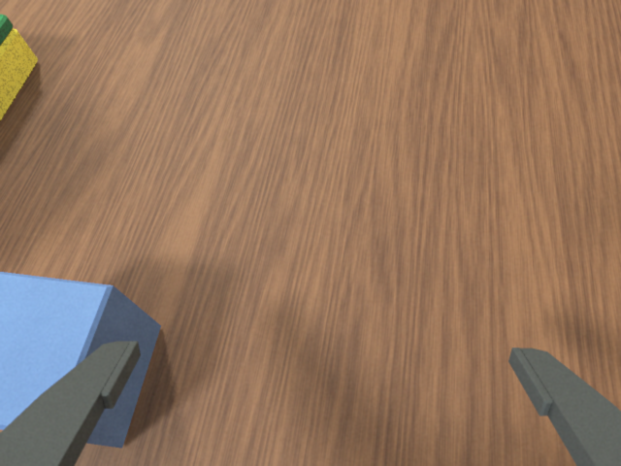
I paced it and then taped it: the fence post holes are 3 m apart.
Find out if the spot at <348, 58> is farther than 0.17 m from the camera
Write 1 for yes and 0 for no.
1

